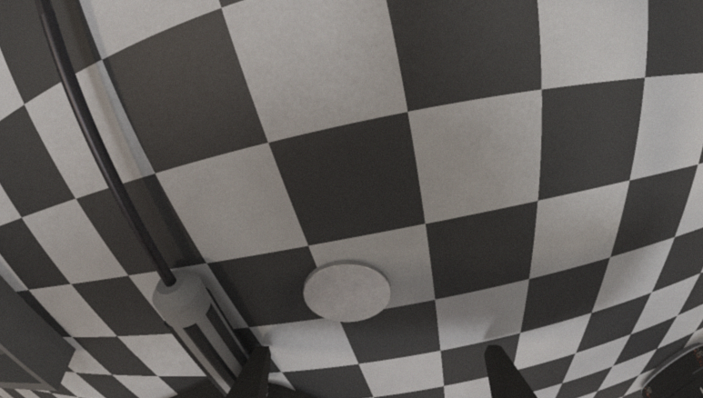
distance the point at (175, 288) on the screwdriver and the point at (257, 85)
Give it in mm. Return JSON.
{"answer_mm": 54}
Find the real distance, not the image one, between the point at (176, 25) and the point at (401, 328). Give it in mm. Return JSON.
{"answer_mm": 102}
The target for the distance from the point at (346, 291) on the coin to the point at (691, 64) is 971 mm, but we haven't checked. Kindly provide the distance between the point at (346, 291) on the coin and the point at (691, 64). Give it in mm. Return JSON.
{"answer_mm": 109}
